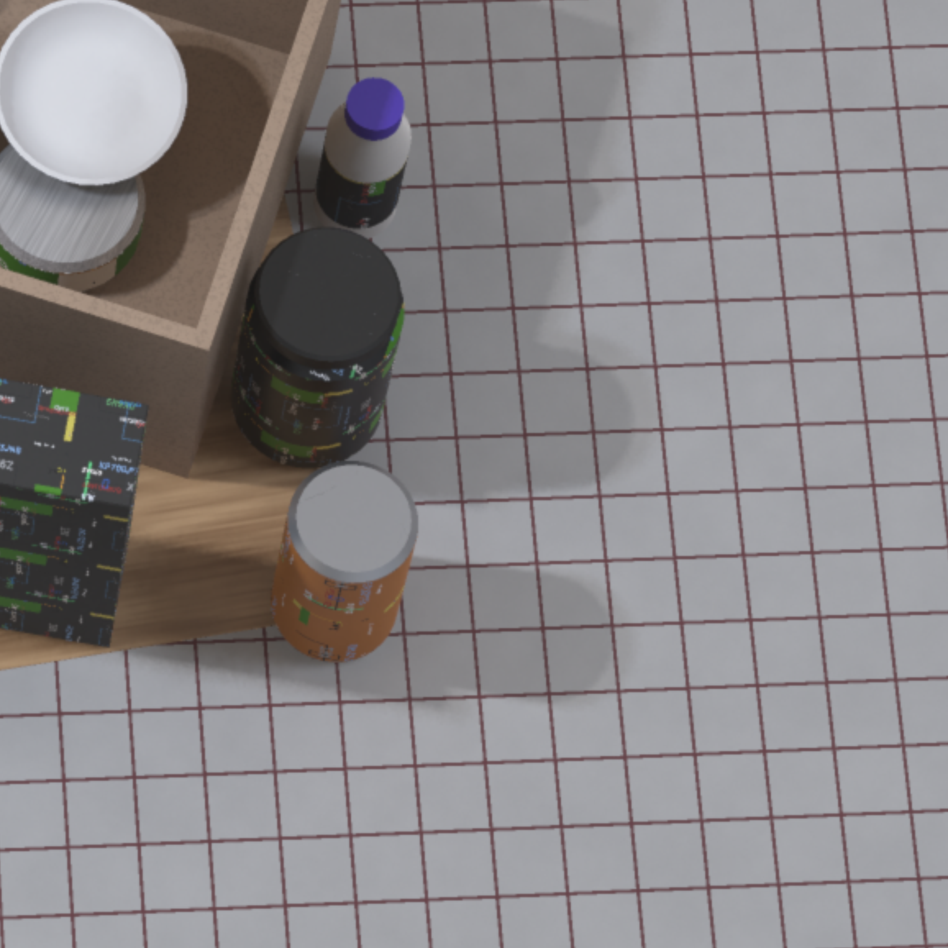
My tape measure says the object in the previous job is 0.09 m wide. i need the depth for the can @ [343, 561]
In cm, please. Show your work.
Actual span: about 6.4 cm
Edges: (281, 546), (405, 577)
Span in the image = sqrt((405 - 281)^2 + (577 - 546)^2) = 128 px
Focal length: about 6670 px
Distance = focal length * actual span / span in the image = 6670 * 6.4 / 128 = 333.5 cm
